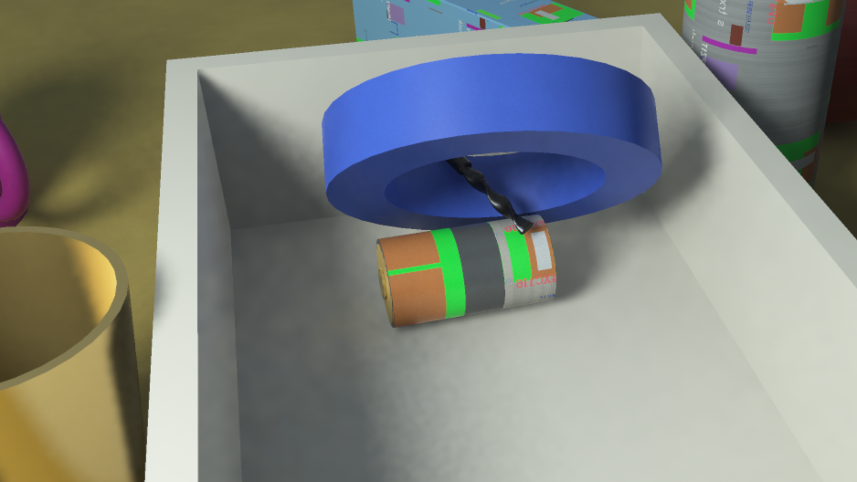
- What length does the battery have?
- The true length of the battery, not its pixel size, is 0.063 m.
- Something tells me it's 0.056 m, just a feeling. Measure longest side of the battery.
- The overall length of the battery works out to 0.063 m.
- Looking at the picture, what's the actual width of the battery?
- For the battery, the width is 0.032 m.
